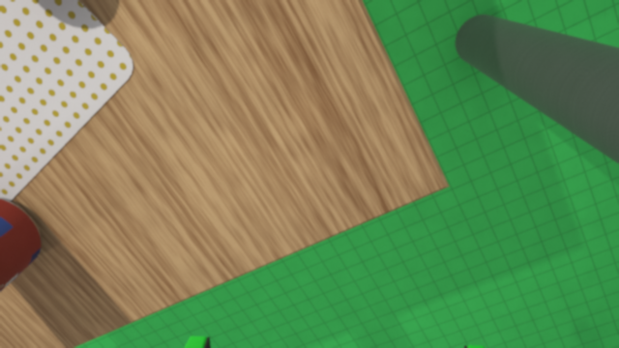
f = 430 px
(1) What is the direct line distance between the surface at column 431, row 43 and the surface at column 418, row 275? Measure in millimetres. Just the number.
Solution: 541
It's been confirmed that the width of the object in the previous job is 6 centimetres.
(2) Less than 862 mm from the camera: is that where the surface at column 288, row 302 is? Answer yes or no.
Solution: no
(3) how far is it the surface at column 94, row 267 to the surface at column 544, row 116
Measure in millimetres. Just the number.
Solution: 854
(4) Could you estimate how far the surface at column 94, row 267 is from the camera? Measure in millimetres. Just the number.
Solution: 288
